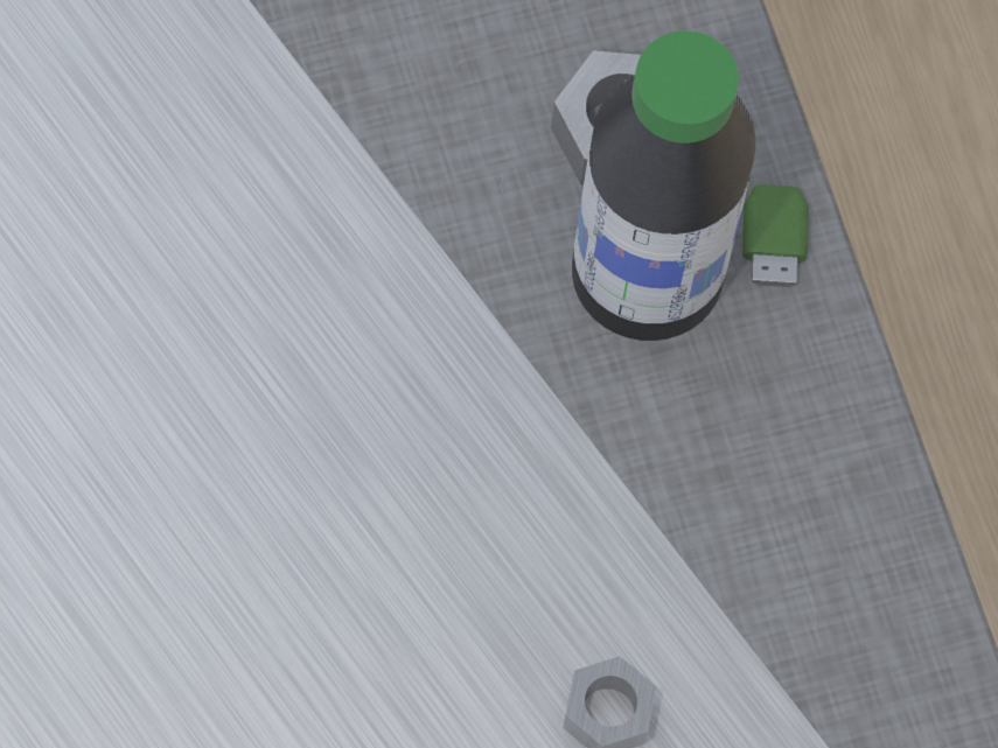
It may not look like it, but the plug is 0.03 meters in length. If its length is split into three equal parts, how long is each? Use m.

0.01 meters

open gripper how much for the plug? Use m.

0.02 meters

